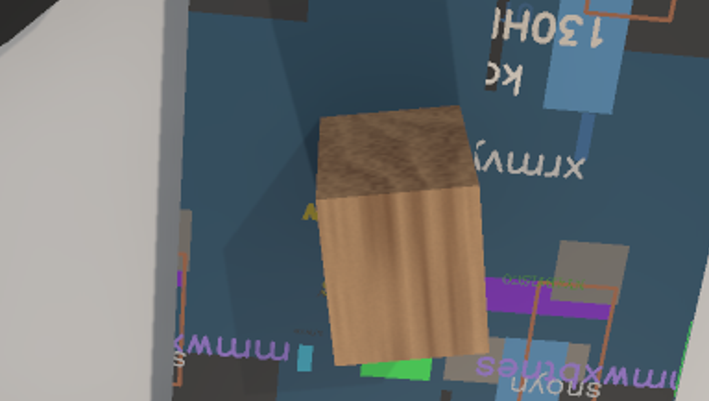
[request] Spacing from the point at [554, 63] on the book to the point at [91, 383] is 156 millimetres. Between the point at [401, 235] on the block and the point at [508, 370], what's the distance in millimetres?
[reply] About 85 millimetres.
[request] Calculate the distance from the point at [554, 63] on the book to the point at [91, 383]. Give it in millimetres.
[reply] 156 millimetres.
